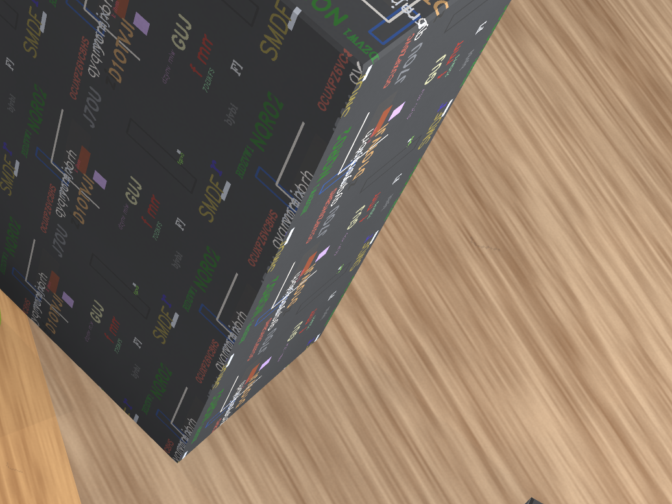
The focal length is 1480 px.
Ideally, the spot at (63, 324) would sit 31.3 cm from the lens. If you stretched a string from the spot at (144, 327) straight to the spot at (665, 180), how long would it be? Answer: about 22.3 cm
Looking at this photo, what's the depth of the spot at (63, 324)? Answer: about 41 cm
